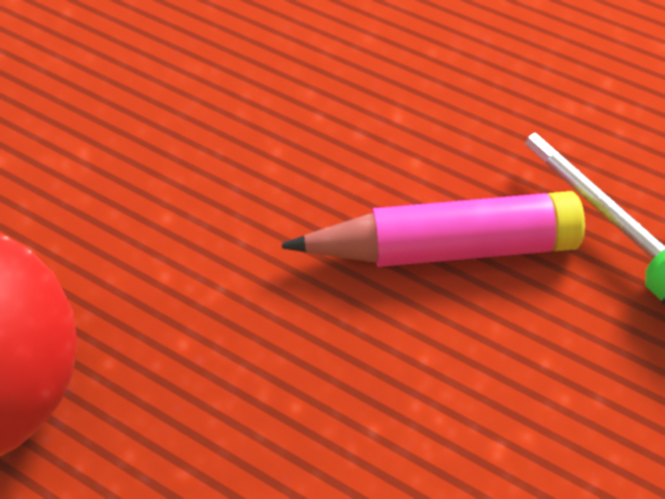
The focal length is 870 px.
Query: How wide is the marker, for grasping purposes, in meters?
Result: 0.017 m
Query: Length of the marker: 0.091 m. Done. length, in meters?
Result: 0.091 m
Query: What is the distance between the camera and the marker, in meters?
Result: 0.259 m
